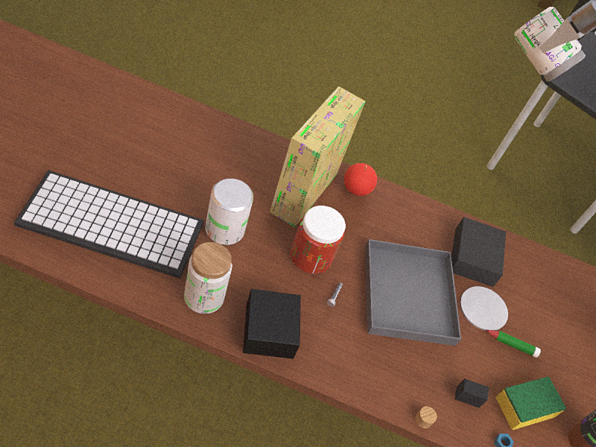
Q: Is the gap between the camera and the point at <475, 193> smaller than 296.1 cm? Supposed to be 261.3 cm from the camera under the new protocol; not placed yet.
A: Yes.
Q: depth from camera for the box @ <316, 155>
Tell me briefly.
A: The box @ <316, 155> is at a depth of 116.9 cm.
